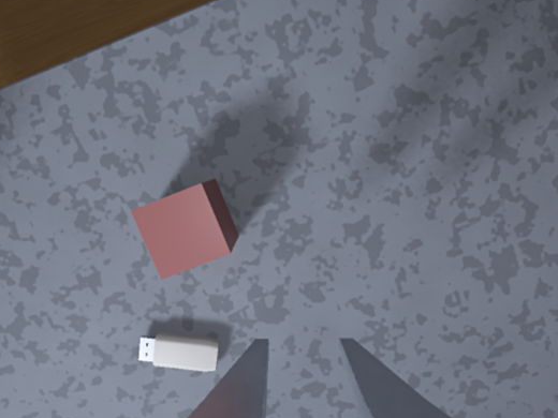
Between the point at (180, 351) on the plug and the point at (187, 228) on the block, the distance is 8.4 centimeters.
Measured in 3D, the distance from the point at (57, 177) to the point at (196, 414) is 15.7 centimeters.
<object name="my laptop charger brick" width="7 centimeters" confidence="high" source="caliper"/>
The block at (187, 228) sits 15.5 centimeters from the camera.
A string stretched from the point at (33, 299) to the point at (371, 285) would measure 20.1 centimeters.
